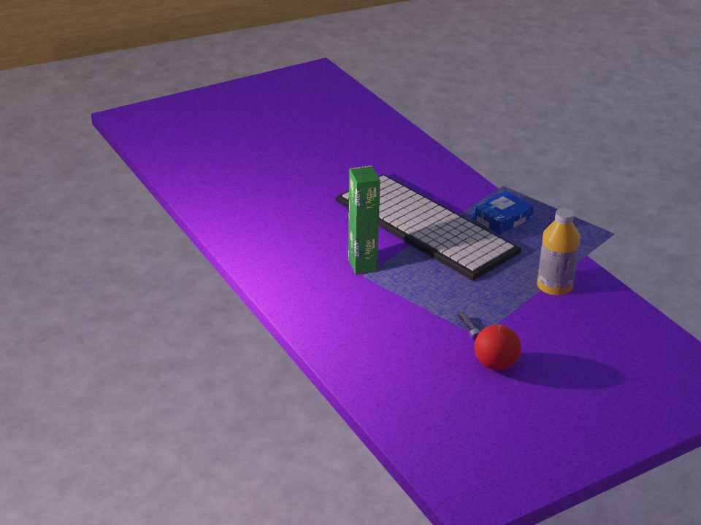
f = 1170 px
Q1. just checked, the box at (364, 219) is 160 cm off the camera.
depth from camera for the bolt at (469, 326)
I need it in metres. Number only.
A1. 1.54

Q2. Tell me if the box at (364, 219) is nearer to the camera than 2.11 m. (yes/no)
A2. Yes.

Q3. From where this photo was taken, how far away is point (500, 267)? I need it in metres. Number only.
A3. 1.67

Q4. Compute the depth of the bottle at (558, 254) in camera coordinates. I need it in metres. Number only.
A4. 1.58

